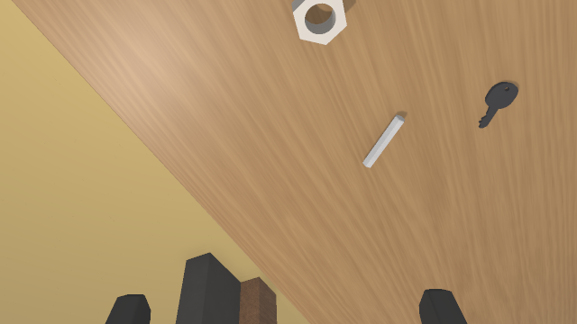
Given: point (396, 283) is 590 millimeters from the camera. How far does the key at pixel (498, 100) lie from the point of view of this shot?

377 millimeters

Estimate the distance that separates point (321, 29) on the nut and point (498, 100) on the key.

189 millimeters

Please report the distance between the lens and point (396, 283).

590 millimeters

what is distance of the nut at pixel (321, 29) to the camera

315 millimeters

